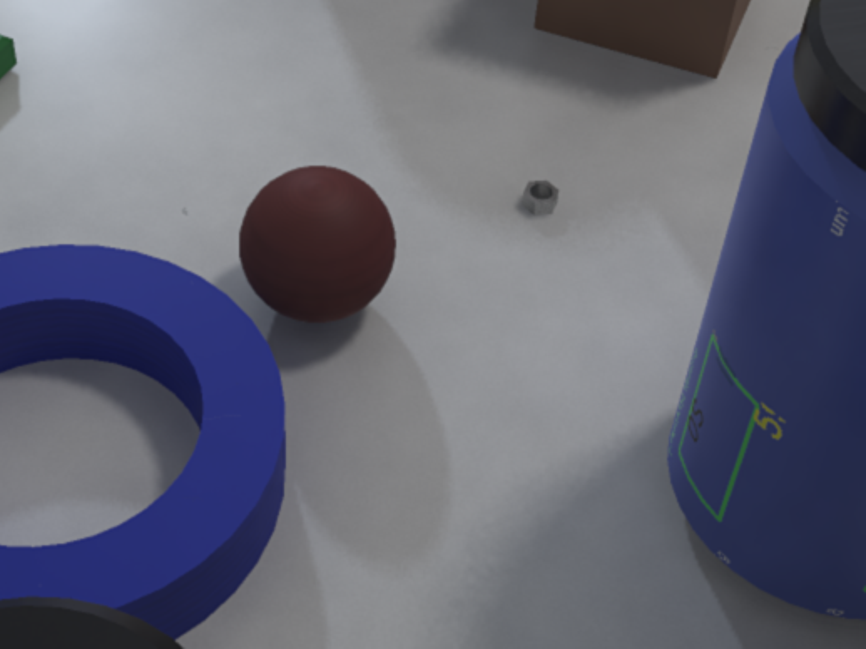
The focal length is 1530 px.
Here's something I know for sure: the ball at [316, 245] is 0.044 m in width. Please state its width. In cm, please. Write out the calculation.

Actual span ≈ 4.4 cm (your figure)
There's nothing to calculate: the width is 4.4 cm.
